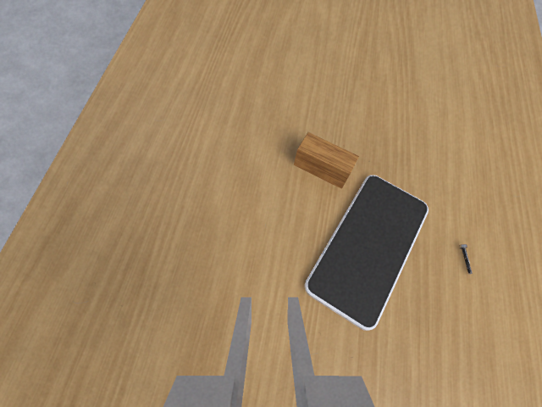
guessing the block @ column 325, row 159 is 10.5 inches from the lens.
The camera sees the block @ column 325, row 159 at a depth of 13.7 inches.
